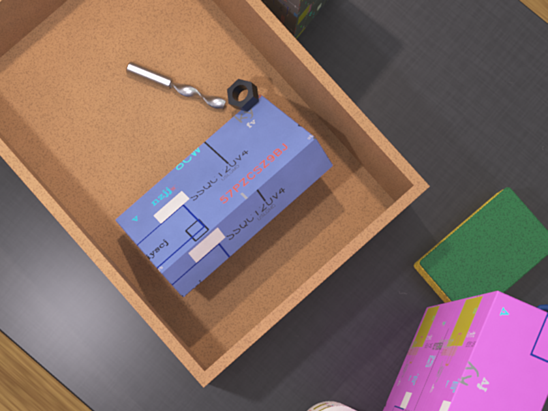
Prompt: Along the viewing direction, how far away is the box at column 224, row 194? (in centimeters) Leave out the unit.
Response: 104.8

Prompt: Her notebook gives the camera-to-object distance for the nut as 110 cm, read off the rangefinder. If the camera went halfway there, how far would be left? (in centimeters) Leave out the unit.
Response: 55

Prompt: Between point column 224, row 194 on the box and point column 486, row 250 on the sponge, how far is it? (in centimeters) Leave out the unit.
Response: 25

